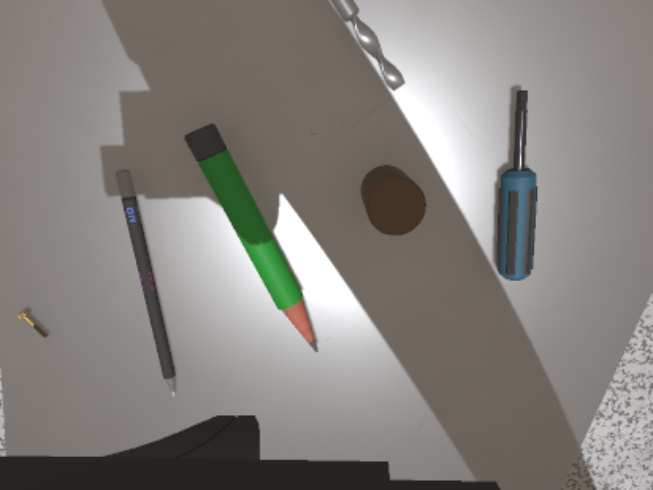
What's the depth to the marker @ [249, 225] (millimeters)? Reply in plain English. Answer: The distance between the lens and the marker @ [249, 225] is 240 mm.
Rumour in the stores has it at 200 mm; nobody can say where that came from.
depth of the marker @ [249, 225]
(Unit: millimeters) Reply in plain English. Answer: In camera coordinates, the marker @ [249, 225] has a depth of 240 mm.
